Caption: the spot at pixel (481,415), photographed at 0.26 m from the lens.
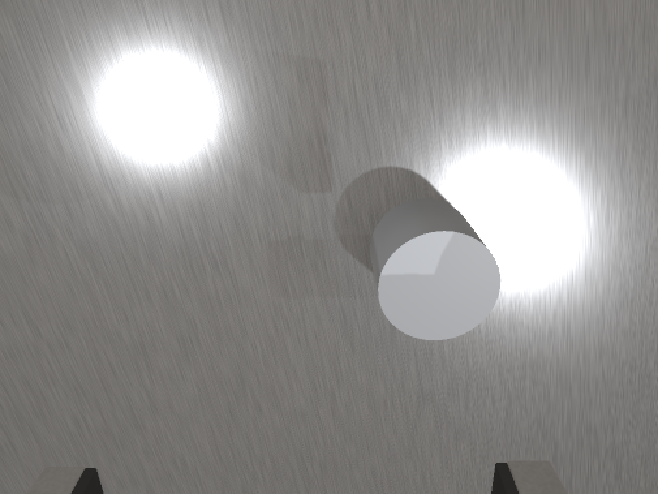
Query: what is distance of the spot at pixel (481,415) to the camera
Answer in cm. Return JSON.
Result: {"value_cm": 26}
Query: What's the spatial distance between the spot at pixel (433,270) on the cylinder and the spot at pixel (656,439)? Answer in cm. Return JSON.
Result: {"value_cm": 18.1}
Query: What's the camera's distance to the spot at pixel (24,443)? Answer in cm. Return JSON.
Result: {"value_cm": 26.6}
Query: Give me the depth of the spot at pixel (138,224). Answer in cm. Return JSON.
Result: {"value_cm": 21.9}
